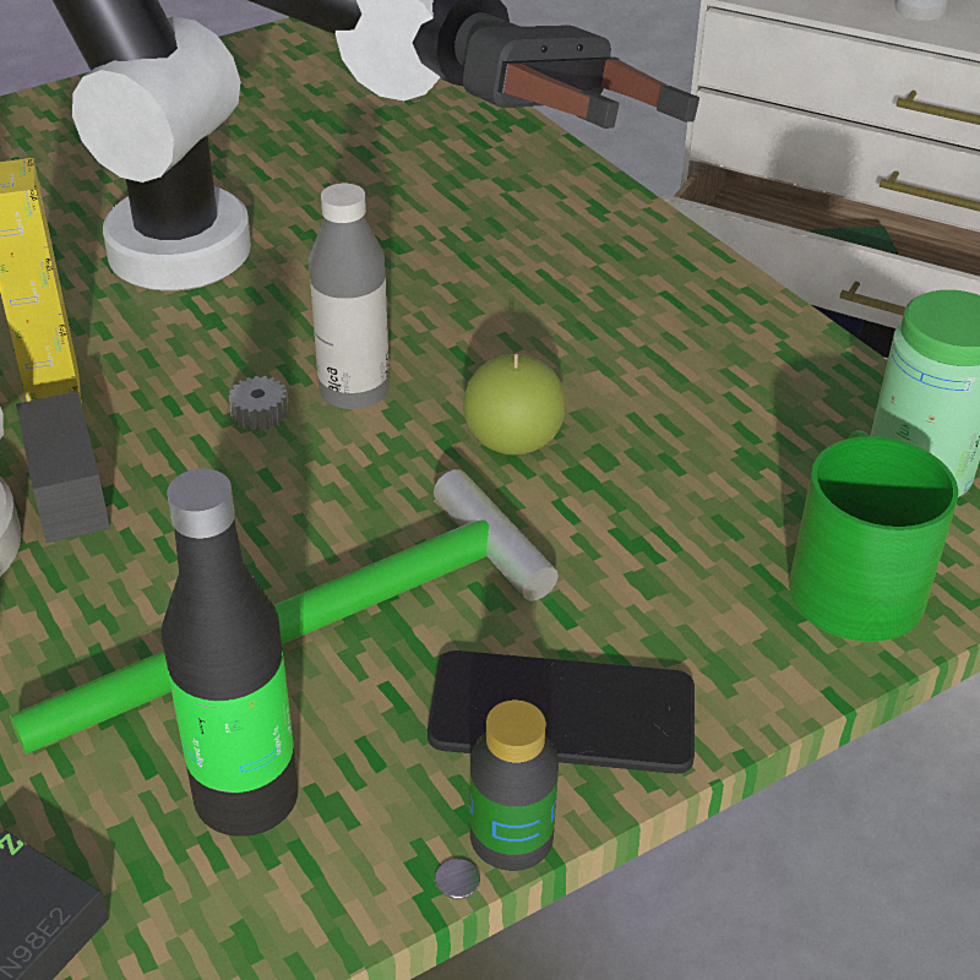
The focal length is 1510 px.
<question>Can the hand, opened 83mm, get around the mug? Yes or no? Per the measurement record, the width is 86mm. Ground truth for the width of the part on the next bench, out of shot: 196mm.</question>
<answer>no</answer>
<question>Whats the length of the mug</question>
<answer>132mm end to end.</answer>
